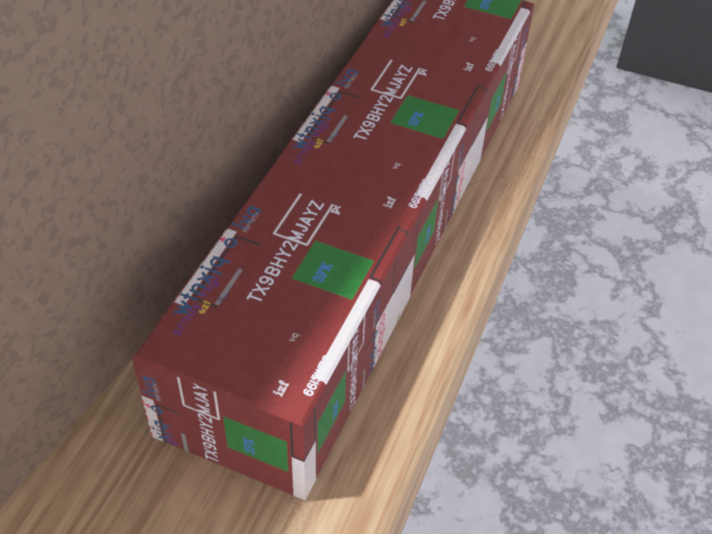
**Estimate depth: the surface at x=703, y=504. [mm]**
1097

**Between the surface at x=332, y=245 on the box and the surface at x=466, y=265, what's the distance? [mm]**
61

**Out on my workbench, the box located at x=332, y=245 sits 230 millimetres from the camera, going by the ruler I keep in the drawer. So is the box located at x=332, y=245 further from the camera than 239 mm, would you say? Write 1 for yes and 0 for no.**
0

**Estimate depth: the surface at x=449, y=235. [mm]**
280

